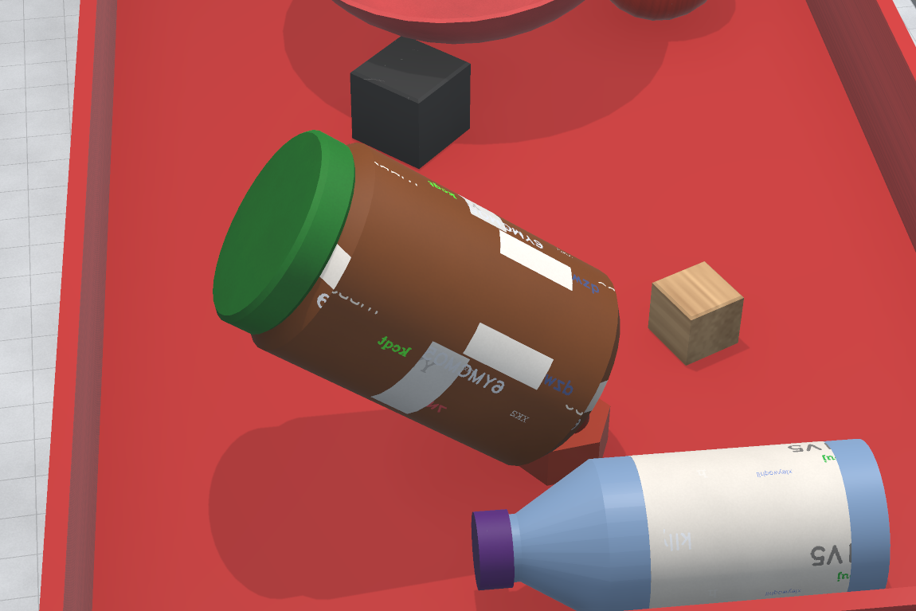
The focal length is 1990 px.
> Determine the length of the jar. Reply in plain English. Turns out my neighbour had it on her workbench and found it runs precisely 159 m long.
159 m can't be right. It looks like about 159 mm.
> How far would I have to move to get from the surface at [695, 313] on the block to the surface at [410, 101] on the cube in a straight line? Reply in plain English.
I get 191 mm.
